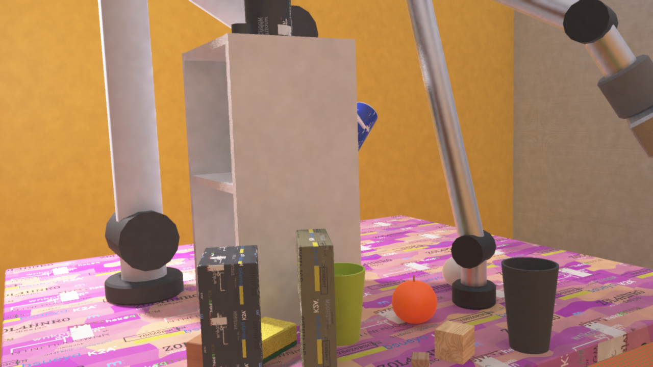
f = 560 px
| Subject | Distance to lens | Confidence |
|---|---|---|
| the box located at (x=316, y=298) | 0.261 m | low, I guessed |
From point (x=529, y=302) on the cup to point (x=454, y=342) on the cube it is 0.108 m.
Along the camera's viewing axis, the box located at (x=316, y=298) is 0.632 m out.
